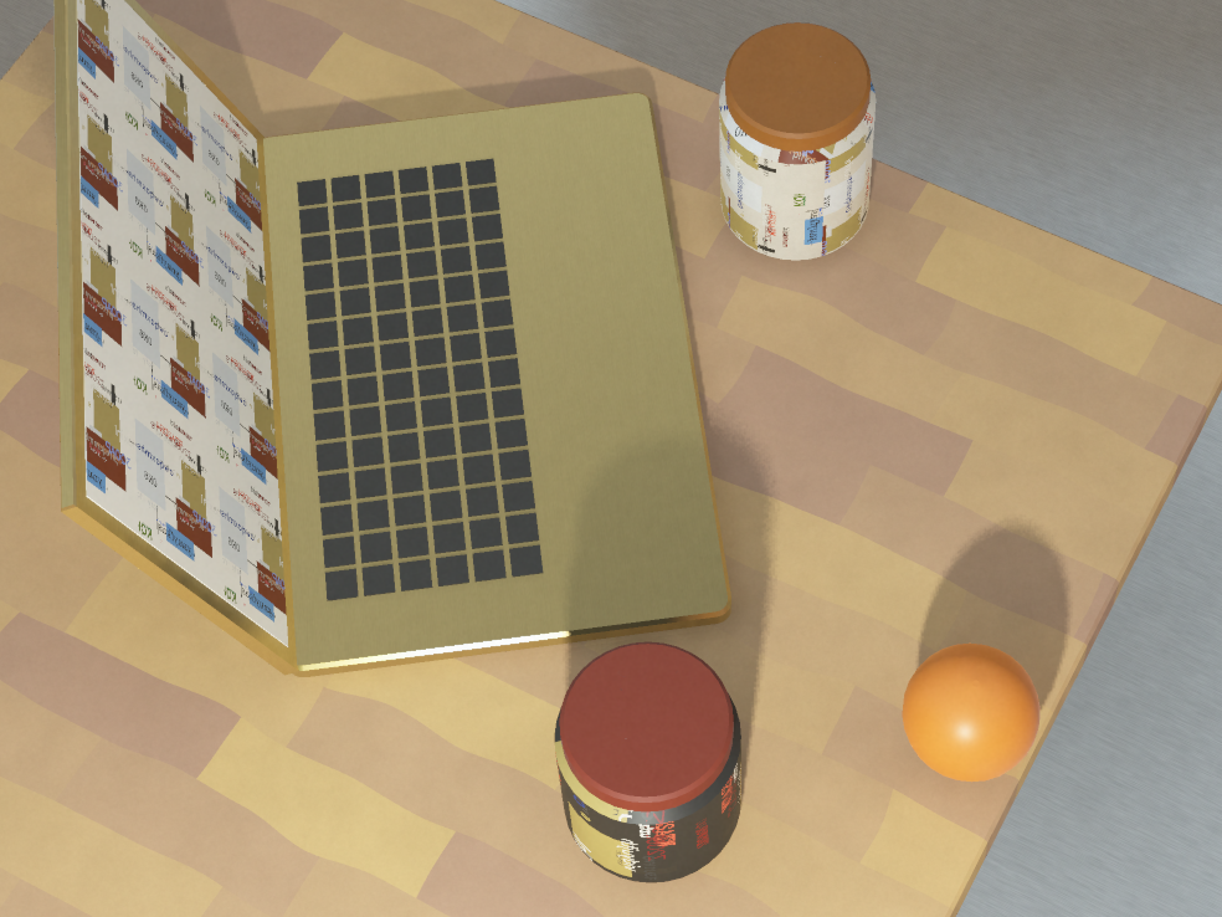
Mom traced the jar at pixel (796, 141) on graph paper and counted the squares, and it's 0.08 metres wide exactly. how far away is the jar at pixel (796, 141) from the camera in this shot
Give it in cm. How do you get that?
Real size ≈ 8.0 cm (your figure)
Opposite edges: (720, 141), (872, 141)
Size in pixels = 872 - 720 = 152 px
Focal length ≈ 2680 px
Distance = focal length * real size / size in pixels = 2680 * 8.0 / 152 = 141.1 cm
